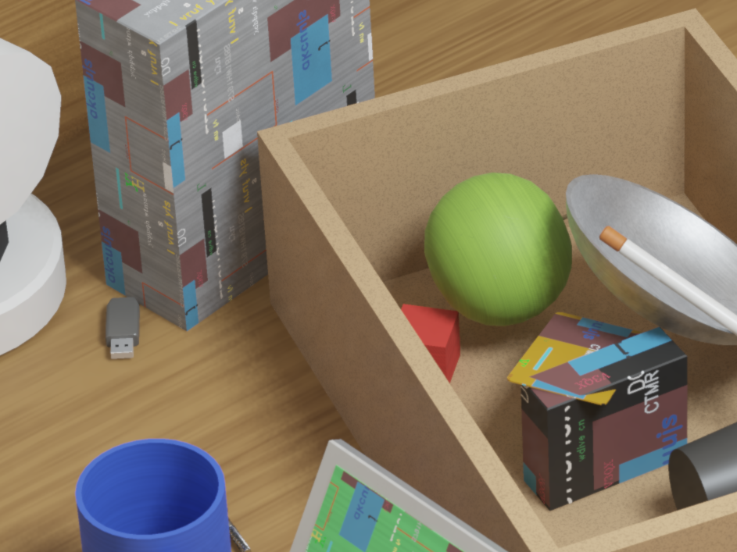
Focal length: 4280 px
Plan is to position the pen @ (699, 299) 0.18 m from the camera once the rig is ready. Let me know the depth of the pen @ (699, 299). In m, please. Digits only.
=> 2.2
